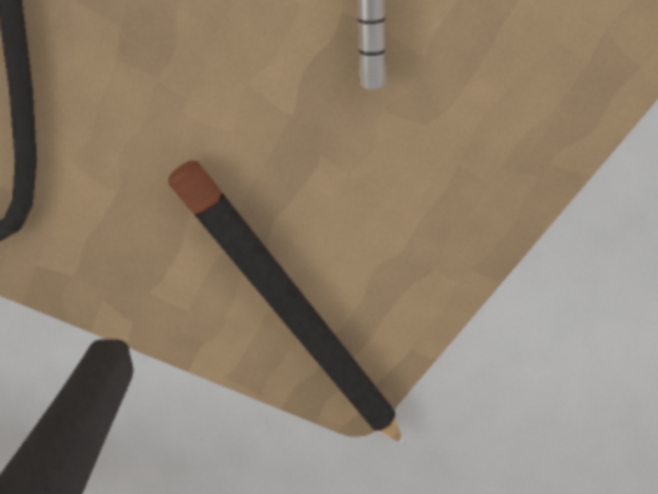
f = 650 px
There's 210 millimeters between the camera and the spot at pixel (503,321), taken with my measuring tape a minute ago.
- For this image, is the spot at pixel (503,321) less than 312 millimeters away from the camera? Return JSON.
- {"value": true}
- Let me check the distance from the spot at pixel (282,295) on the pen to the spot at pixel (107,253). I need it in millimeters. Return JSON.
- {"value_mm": 58}
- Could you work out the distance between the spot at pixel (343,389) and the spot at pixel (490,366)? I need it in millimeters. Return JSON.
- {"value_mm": 51}
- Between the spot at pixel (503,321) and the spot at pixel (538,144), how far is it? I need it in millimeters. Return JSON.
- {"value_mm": 64}
